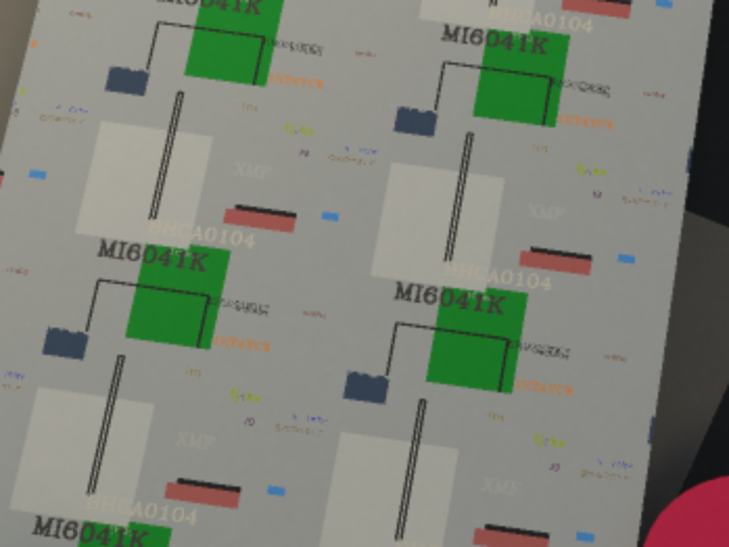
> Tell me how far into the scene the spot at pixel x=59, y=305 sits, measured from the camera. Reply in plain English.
The spot at pixel x=59, y=305 sits about 74.8 cm away.
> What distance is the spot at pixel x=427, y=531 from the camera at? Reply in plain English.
About 72.1 cm.
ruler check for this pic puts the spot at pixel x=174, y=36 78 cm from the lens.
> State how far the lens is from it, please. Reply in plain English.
78 cm from the camera.
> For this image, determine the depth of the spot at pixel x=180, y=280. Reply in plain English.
Depth: 75 cm.
